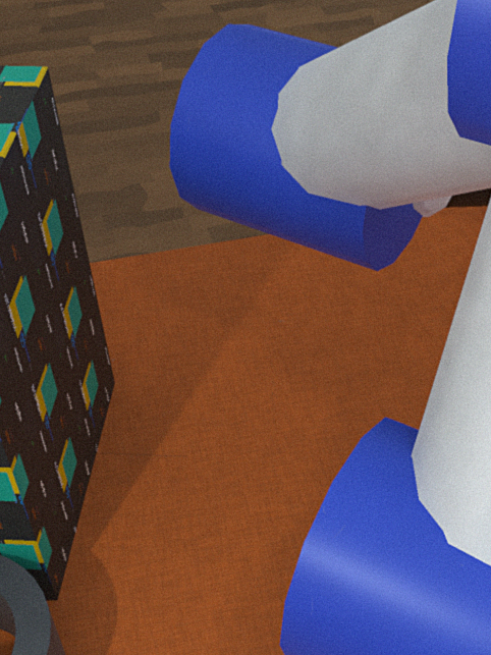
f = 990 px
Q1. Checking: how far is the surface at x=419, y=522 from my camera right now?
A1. 33.5cm.

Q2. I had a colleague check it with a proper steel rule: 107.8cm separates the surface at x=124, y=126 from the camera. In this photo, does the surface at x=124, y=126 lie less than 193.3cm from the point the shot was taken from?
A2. Yes.

